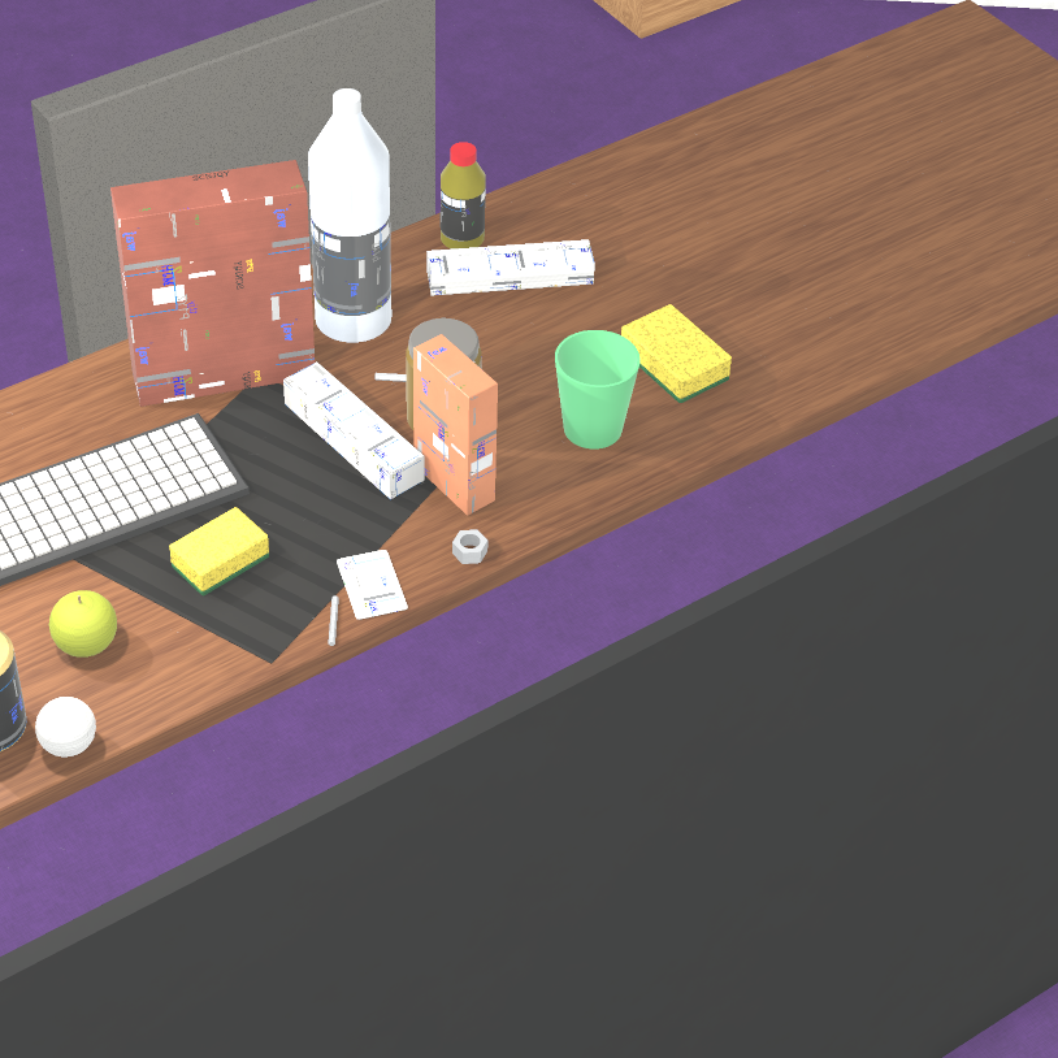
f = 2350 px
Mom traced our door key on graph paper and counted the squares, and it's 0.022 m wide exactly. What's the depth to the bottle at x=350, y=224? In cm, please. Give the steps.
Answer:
Physical span ≈ 8.5 cm
Edge pixels: (310, 216), (388, 215)
Span in pixels = sqrt((388 - 310)^2 + (216 - 215)^2) = 78 px
Distance = focal length * physical span / span in pixels = 2350 * 8.5 / 78 = 256.1 cm
